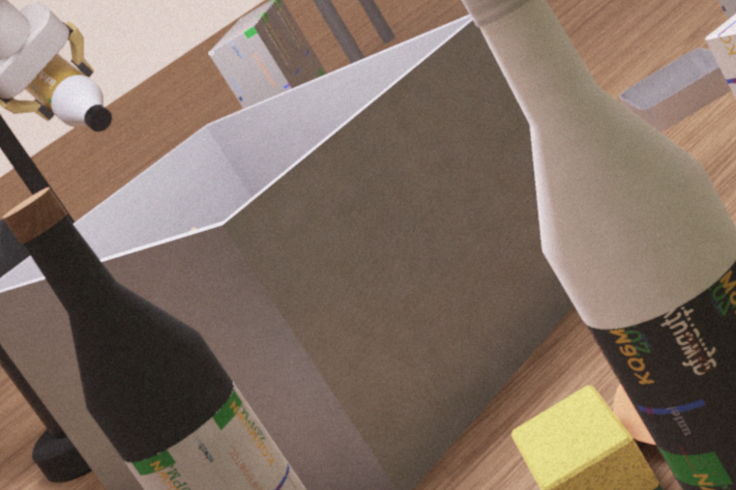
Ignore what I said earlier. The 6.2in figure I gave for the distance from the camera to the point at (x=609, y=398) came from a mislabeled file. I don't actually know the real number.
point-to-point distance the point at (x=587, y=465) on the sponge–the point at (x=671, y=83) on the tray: 28.8in
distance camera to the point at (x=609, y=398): 33.2in
